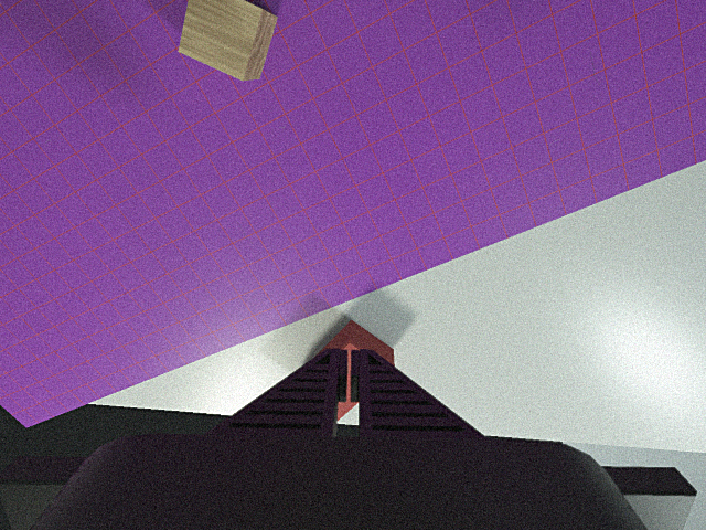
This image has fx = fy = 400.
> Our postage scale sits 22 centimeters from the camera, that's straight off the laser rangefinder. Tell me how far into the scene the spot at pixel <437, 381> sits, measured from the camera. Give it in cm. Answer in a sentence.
Along the camera's viewing axis, the spot at pixel <437, 381> is 22.4 centimeters out.
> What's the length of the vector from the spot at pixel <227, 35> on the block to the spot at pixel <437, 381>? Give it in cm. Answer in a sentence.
A straight line from the spot at pixel <227, 35> on the block to the spot at pixel <437, 381> would be 18.9 centimeters long.
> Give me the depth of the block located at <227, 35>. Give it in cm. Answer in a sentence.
Measured from the camera, the block located at <227, 35> is 13.3 centimeters away.
